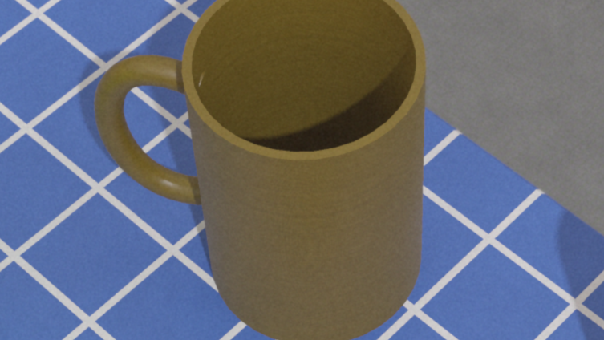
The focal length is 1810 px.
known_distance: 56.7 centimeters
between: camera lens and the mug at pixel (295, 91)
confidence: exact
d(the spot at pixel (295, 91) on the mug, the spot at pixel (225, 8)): 5.5 centimeters
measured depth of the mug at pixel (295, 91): 56.7 centimeters
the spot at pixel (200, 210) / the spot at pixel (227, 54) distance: 7.9 centimeters
